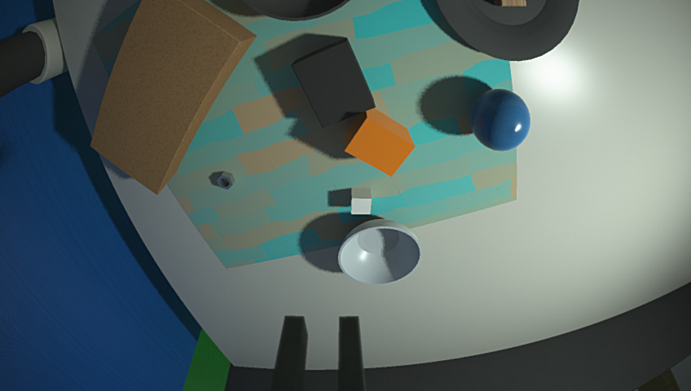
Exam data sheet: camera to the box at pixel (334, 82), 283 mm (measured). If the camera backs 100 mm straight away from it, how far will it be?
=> 383 mm
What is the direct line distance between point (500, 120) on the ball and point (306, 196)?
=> 250 mm
